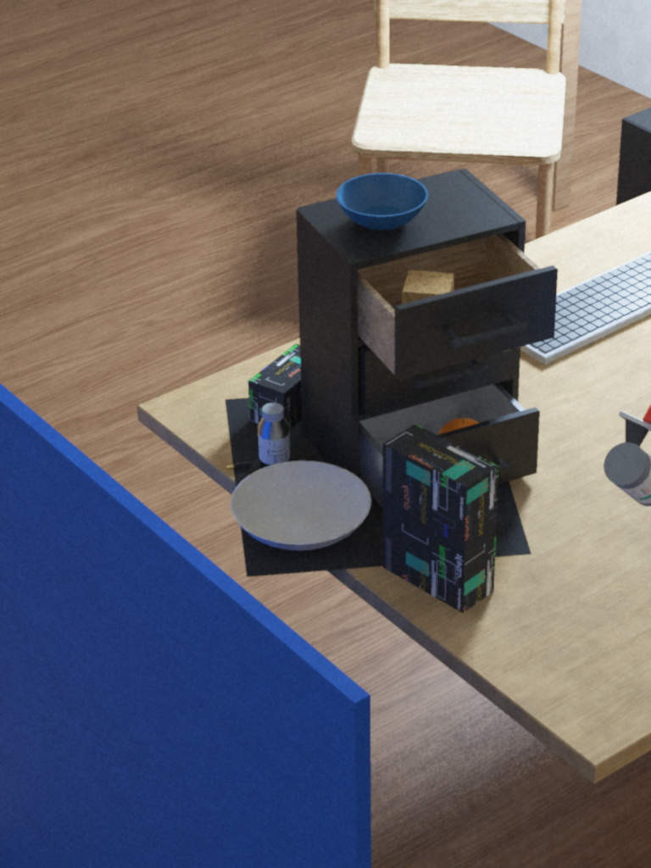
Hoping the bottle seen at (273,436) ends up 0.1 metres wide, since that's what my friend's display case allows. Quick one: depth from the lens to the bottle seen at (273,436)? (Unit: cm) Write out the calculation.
True span ≈ 4.2 cm
Edges: (259, 435), (288, 434)
Apparent span = √((288 - 259)² + (435 - 434)²) = 29 px
Focal length ≈ 2080 px
Depth = focal length · true span / apparent span = 2080 · 4.2 / 29 = 301.2 cm
